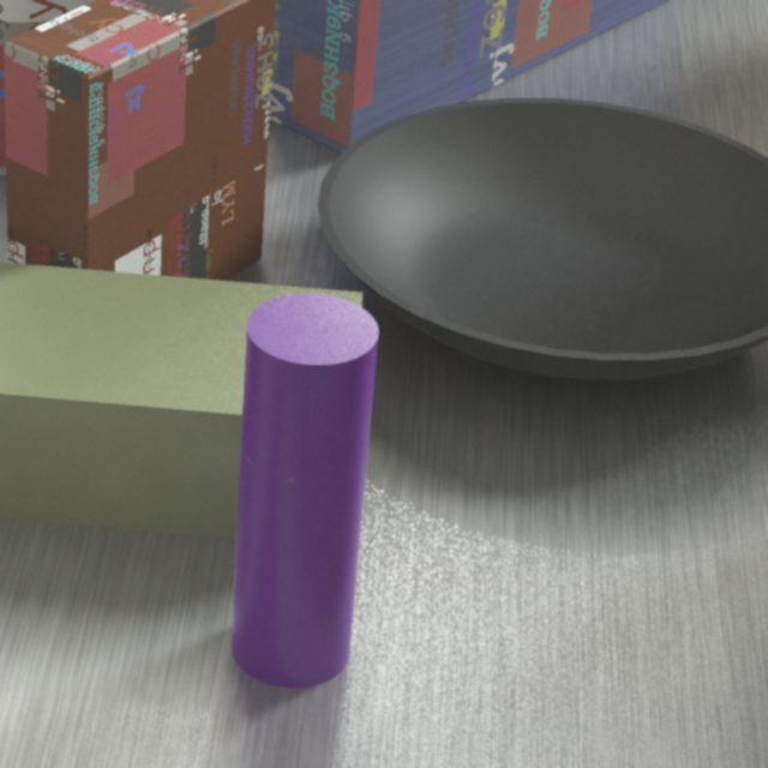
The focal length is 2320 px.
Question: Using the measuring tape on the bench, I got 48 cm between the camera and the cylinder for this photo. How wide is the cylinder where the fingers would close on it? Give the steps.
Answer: Depth = 48.0 cm (as stated)
Endpoints: (239, 485), (362, 496)
Apparent span = sqrt((362 - 239)^2 + (496 - 485)^2) = 123 px
Actual span = depth * apparent span / focal length = 48.0 * 123 / 2320 = 2.5 cm
